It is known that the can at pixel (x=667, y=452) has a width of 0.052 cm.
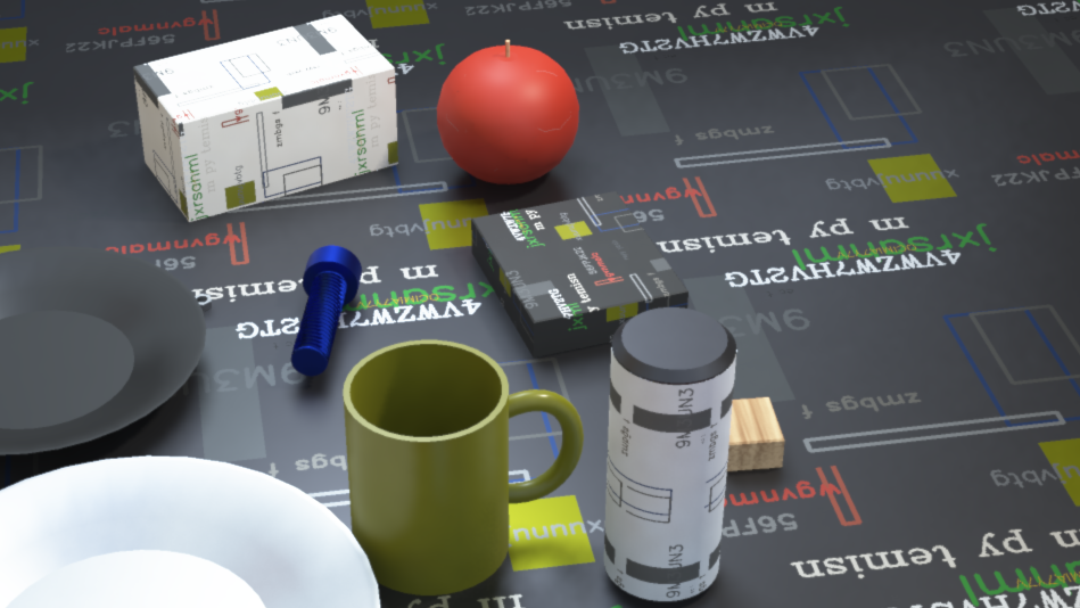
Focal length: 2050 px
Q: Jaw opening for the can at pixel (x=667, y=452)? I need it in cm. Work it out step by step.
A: 0.052 cm can't be right, so I'll go by the picture.
Distance ~ 89.3 cm
Edge pixels: (608, 452), (727, 457)
Span in pixels = sqrt((727 - 608)**2 + (457 - 452)**2) = 119 px
Actual span = distance * span in pixels / focal length = 89.3 * 119 / 2050 = 5.2 cm
